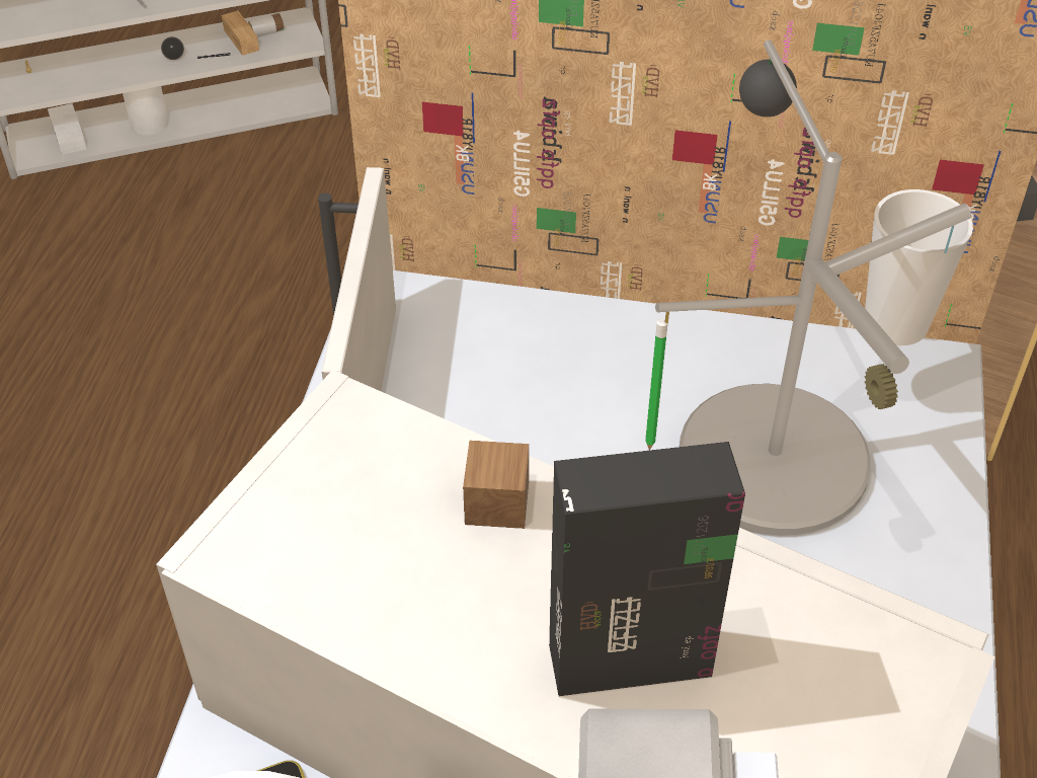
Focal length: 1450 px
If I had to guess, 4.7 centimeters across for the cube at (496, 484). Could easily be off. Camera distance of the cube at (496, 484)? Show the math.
True span ≈ 3.9 cm
Edges: (464, 482), (528, 486)
Apparent span = √((528 − 464)² + (486 − 482)²) = 64 px
Depth = focal length × true span ÷ apparent span = 1450 × 3.9 ÷ 64 = 88.4 cm
